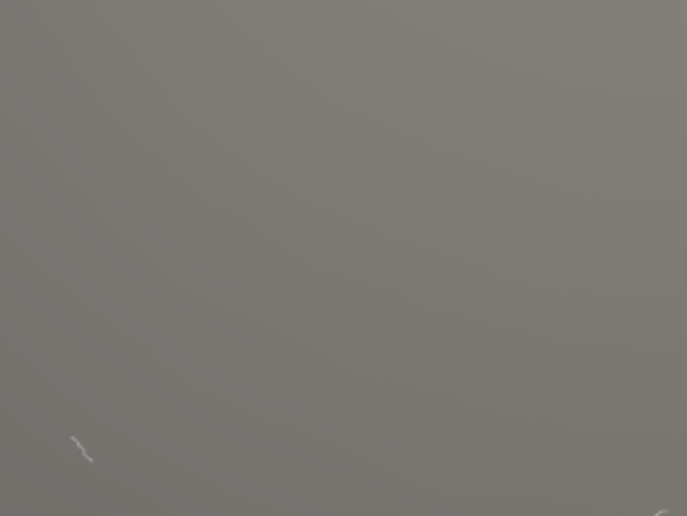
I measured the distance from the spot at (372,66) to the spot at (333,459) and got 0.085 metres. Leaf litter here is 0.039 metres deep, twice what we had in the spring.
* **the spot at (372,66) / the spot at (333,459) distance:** 0.085 metres
